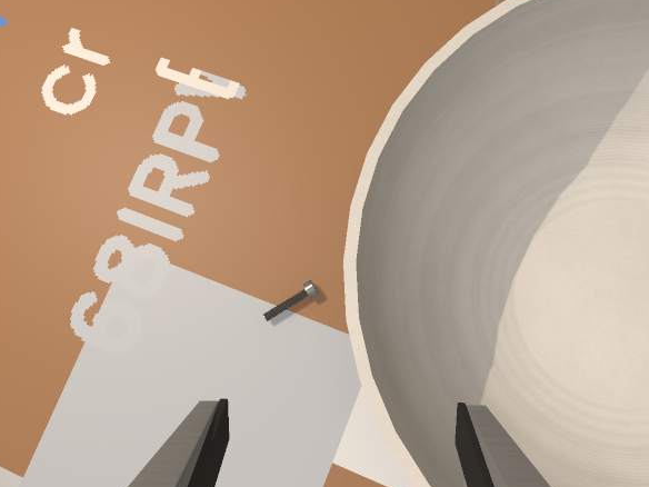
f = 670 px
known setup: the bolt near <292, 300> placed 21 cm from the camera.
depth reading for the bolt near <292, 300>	21 cm.
